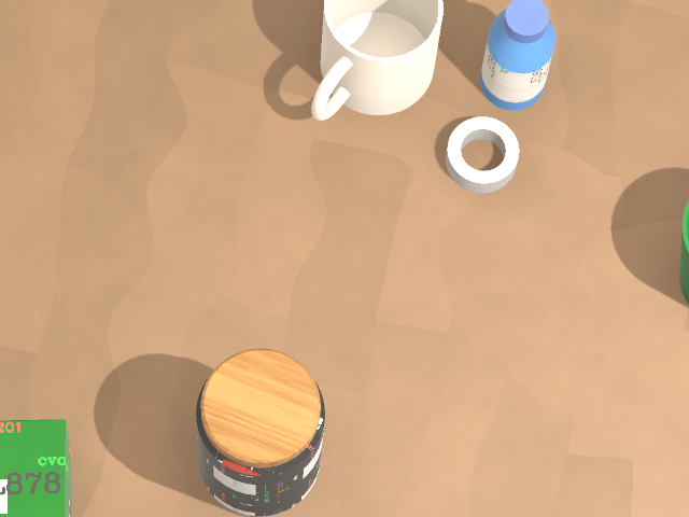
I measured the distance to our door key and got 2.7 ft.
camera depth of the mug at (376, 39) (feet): 7
